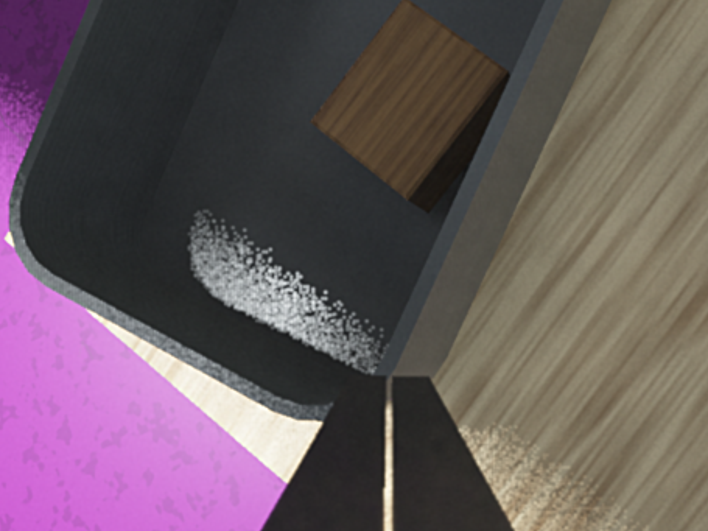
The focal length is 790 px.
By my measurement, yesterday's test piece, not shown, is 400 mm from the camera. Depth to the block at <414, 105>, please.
About 191 mm
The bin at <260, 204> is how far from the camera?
About 230 mm
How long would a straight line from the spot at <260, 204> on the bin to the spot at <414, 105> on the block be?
About 61 mm
